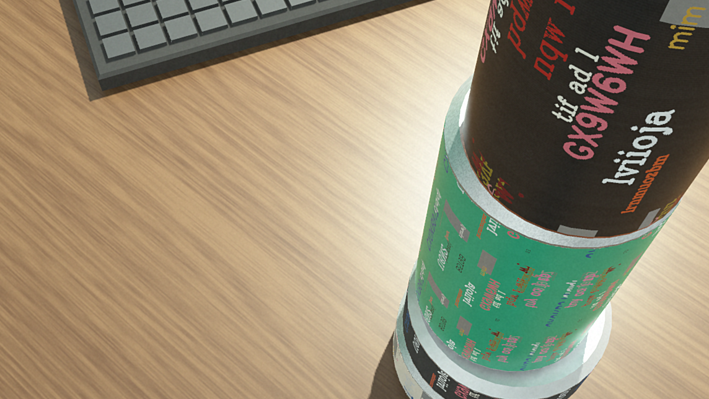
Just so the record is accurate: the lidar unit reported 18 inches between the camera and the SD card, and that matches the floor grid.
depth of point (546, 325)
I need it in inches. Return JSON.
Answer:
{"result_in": 10.8}
